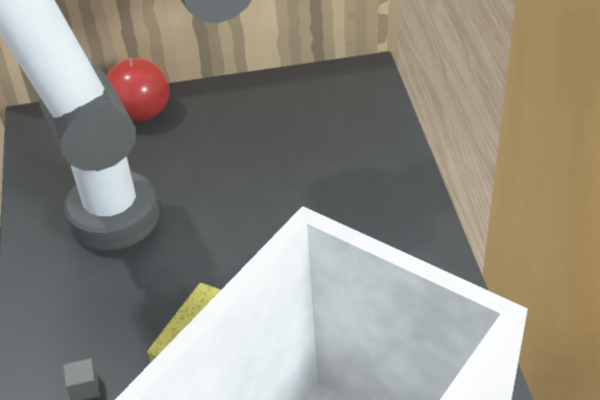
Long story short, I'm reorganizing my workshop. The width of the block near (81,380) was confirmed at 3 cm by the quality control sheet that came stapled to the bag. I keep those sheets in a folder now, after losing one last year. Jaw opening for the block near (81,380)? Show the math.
Physical span = 3.0 cm (as stated)
Answer: 3.0 cm
